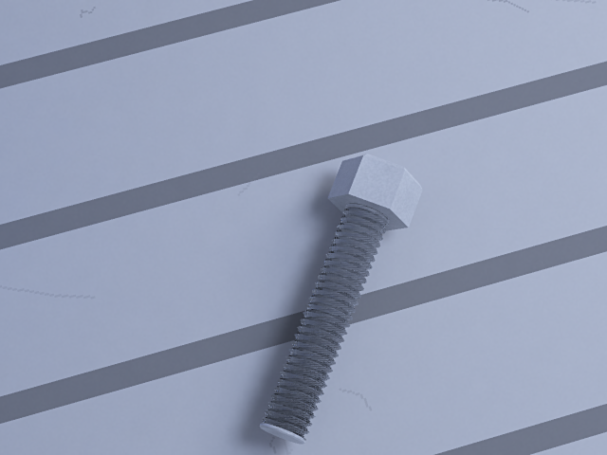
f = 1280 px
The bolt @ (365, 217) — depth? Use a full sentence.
Relative to the camera, the bolt @ (365, 217) sits at a depth of 42.1 centimetres.

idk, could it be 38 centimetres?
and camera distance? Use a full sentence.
The distance between the lens and the bolt @ (365, 217) is 42.1 centimetres.

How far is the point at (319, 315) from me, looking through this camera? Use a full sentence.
The distance from the camera to the point at (319, 315) is 41.2 centimetres.

